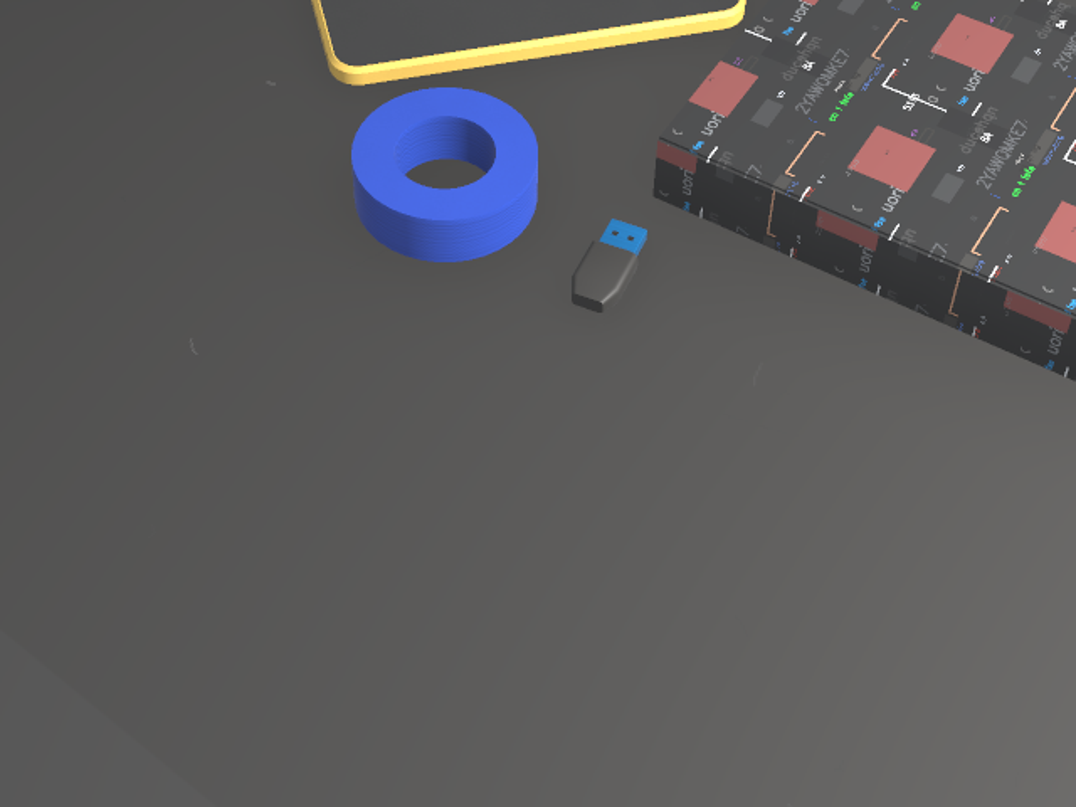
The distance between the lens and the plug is 63.9 centimetres.
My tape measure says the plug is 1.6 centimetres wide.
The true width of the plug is 1.6 centimetres.
